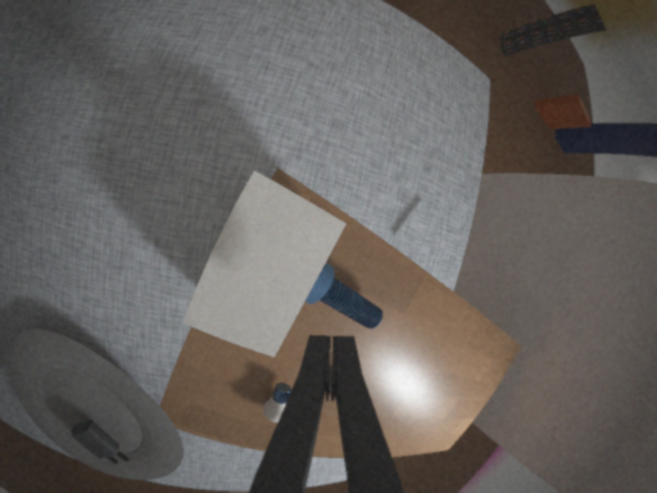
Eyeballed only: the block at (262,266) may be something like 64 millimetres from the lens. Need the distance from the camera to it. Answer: about 121 millimetres
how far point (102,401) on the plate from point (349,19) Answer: about 406 millimetres
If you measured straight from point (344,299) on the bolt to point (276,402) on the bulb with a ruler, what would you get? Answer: about 107 millimetres
